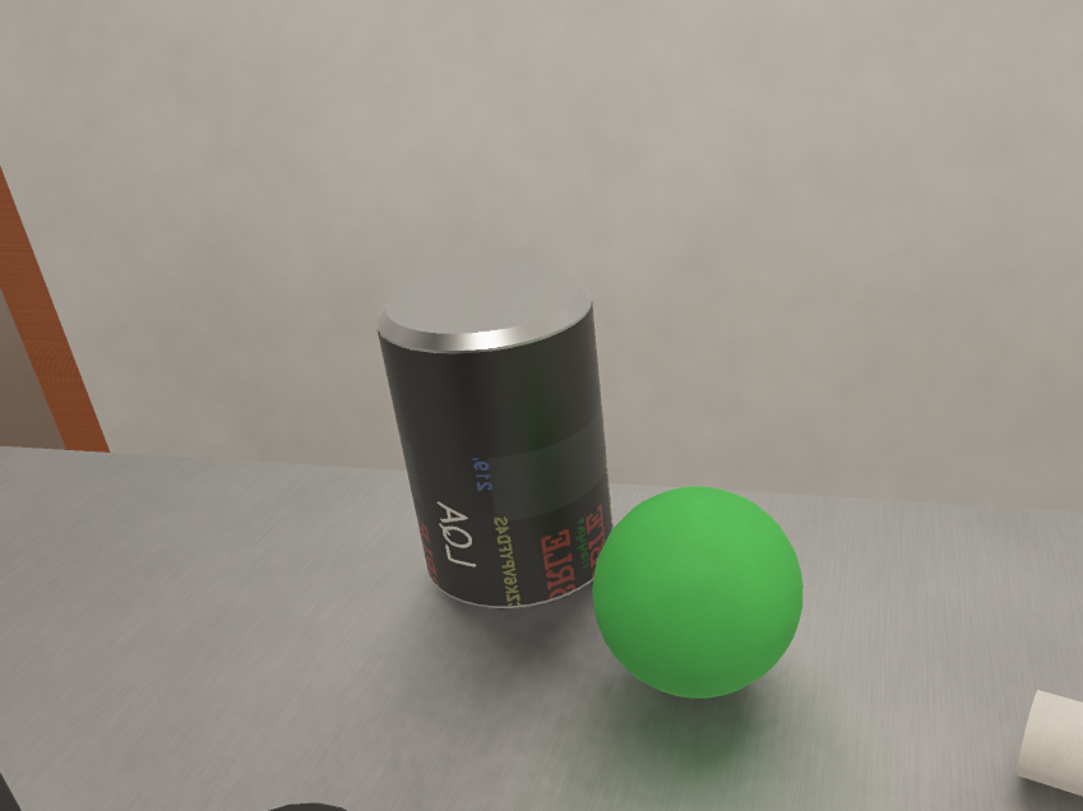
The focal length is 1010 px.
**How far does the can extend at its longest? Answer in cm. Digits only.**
12.5

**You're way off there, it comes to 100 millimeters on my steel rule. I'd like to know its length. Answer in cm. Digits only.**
10

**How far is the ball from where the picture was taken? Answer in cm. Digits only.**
23.2

